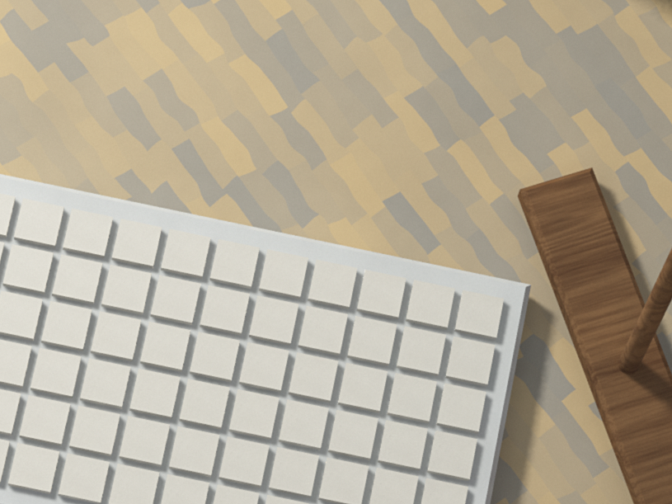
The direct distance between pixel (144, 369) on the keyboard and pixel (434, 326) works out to 0.11 meters.
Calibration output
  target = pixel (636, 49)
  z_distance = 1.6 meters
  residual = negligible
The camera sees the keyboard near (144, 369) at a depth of 1.52 meters.
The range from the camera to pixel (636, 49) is 1.6 meters.
